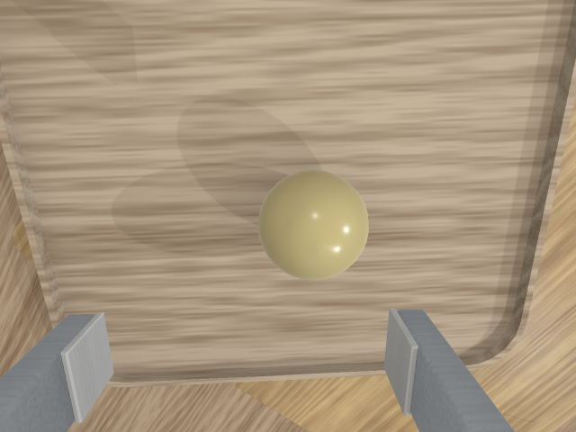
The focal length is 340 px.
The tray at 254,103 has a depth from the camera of 0.184 m.
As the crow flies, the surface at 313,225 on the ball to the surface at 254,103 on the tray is 0.079 m.
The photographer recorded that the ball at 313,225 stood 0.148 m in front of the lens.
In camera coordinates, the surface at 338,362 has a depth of 0.237 m.
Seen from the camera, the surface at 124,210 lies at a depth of 0.199 m.
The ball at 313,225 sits 0.148 m from the camera.
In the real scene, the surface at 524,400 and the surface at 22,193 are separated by 0.363 m, point to point.
